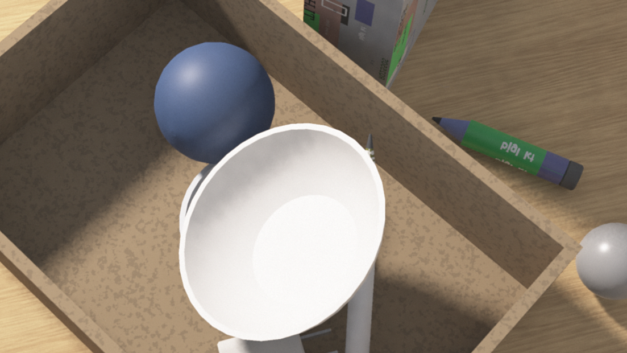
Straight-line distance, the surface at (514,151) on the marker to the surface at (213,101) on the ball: 18.4cm.
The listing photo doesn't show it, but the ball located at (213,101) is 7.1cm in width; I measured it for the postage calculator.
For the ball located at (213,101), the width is 7.1cm.
